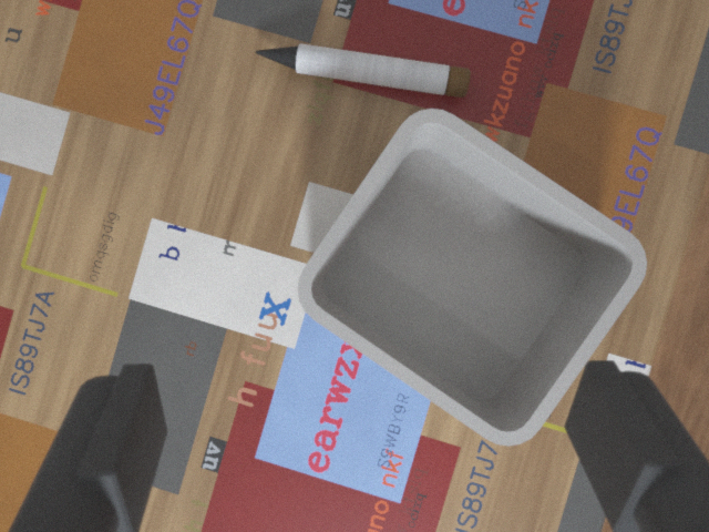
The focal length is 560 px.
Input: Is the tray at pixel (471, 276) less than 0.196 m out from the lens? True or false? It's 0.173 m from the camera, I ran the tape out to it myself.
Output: True
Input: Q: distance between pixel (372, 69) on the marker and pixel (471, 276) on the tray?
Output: 0.069 m
